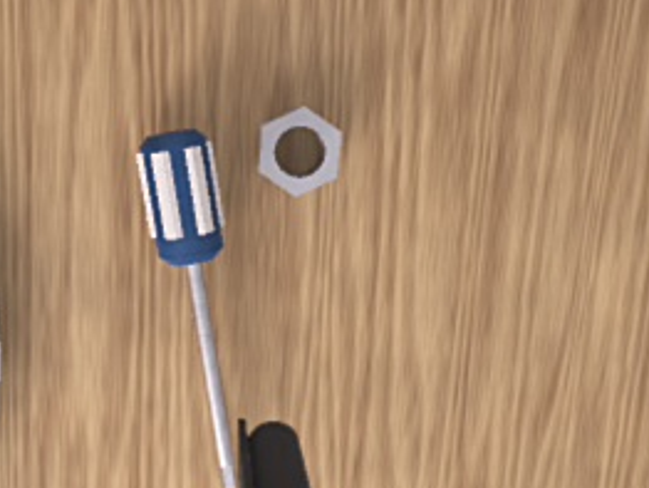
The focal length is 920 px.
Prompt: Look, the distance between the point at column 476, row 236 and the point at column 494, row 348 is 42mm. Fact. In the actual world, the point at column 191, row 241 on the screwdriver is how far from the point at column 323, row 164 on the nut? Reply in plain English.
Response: The 3D distance between the point at column 191, row 241 on the screwdriver and the point at column 323, row 164 on the nut comes to 50mm.

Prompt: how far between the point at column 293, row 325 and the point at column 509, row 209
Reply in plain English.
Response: A straight line from the point at column 293, row 325 to the point at column 509, row 209 would be 86mm long.

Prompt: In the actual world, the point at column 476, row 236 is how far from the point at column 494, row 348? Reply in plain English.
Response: The segment joining the point at column 476, row 236 and the point at column 494, row 348 has a length of 42mm.

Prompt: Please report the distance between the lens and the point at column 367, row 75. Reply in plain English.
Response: In camera coordinates, the point at column 367, row 75 has a depth of 315mm.

